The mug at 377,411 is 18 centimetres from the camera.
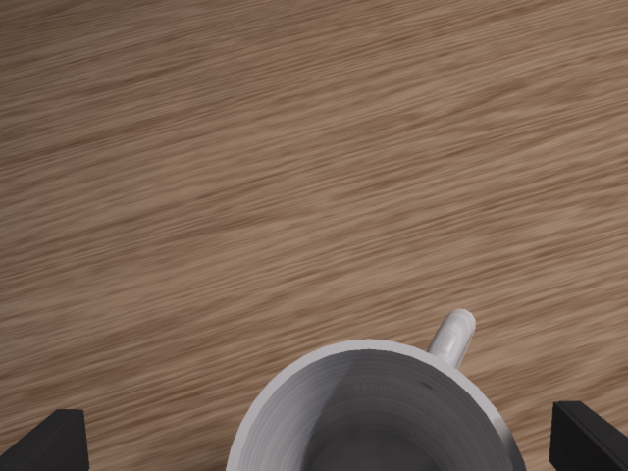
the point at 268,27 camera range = 44 centimetres
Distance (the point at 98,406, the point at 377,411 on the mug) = 15 centimetres
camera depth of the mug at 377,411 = 18 centimetres
